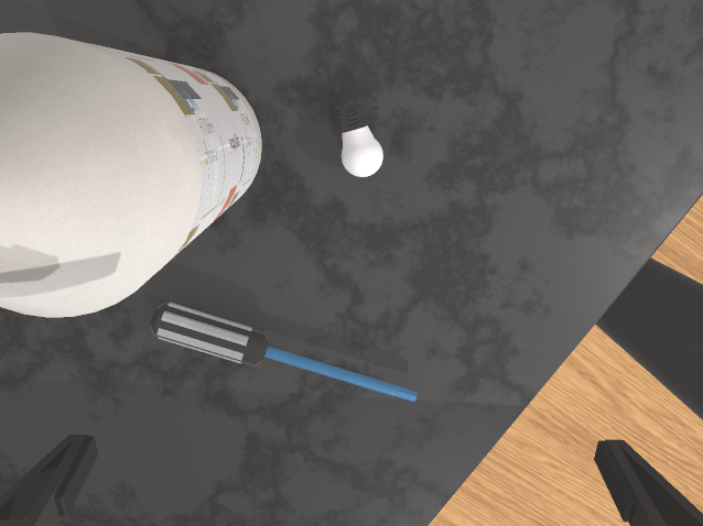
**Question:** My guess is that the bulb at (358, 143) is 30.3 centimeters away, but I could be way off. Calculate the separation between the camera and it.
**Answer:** 27.5 centimeters

